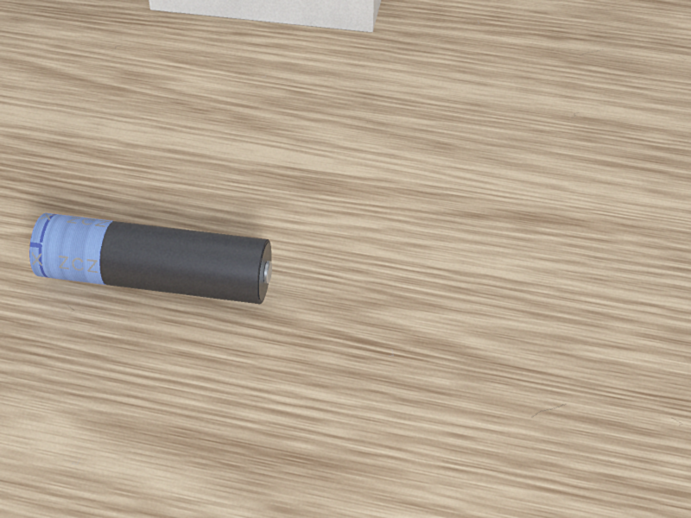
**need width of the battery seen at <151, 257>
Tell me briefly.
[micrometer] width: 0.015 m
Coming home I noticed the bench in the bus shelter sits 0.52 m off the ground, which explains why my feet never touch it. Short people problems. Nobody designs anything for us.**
Width-wise, the battery seen at <151, 257> comes in at 0.015 m.

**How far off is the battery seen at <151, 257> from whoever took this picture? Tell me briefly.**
The camera sees the battery seen at <151, 257> at a depth of 0.25 m.

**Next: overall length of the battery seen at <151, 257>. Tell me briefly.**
The true length of the battery seen at <151, 257>, not its pixel size, is 0.058 m.

